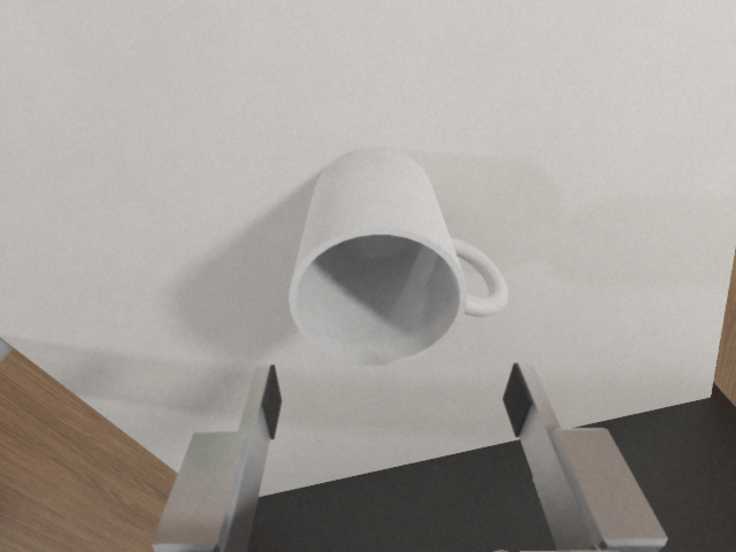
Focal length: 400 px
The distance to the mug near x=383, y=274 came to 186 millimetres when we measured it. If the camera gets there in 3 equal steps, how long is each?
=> 62 millimetres
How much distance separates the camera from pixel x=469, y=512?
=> approx. 272 millimetres
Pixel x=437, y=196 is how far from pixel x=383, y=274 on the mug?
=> approx. 44 millimetres
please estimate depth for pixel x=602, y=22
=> approx. 143 millimetres
